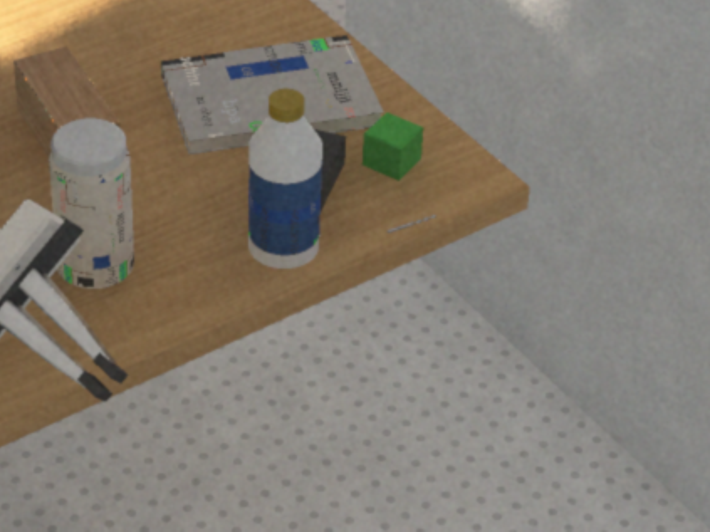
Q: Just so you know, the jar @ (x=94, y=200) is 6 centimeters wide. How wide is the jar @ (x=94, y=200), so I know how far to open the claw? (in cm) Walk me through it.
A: Actual size = 6.0 cm (given)
Answer: 6.0 cm
